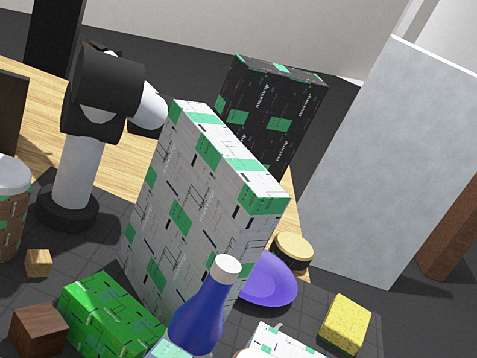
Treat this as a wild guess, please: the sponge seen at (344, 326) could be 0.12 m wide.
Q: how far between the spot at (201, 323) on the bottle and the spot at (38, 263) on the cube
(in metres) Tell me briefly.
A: Just about 0.292 m.
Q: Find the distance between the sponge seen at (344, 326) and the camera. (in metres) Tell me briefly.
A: Depth: 0.943 m.
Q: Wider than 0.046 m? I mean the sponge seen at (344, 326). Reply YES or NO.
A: YES
